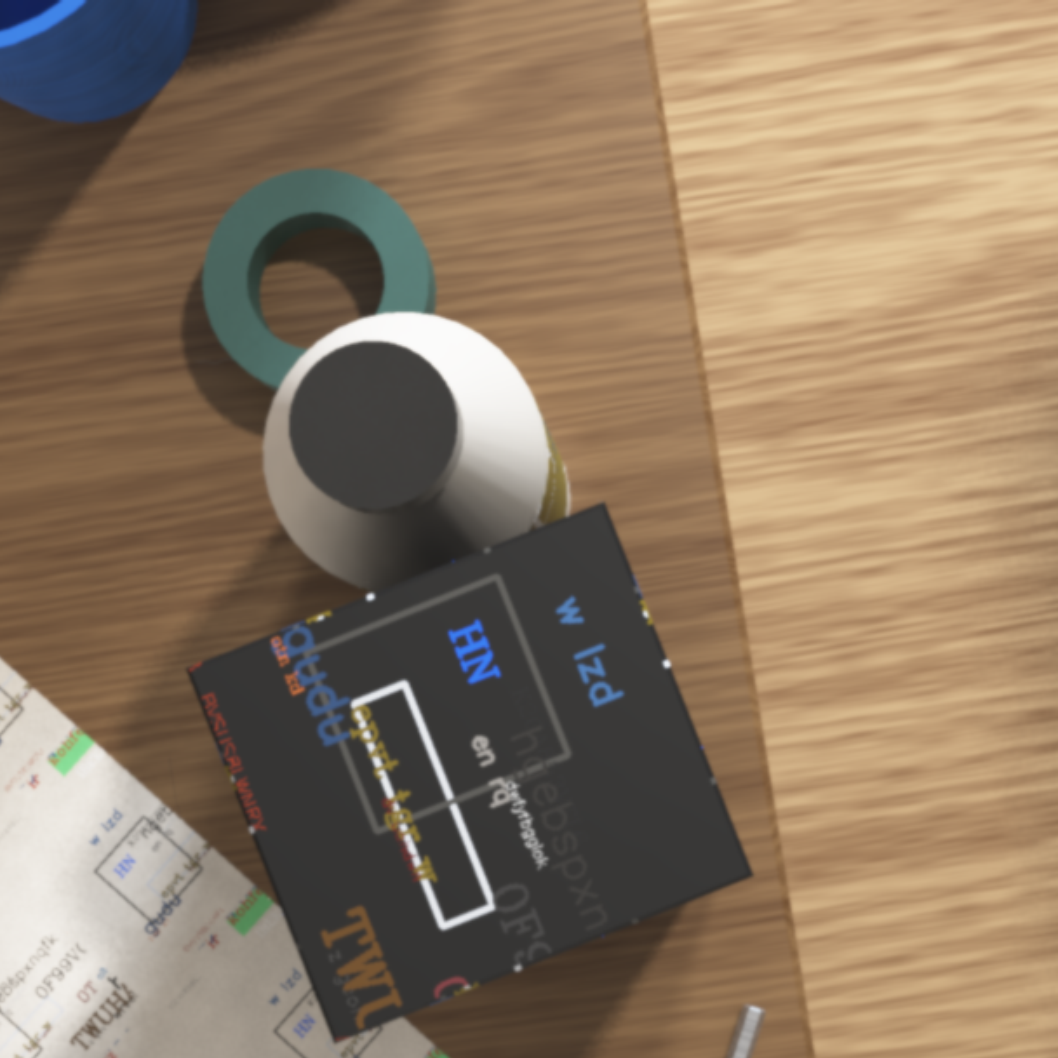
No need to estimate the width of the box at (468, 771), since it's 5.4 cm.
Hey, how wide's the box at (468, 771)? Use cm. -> It's 5.4 cm, as stated.
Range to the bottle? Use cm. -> The camera is 34.6 cm from the bottle.
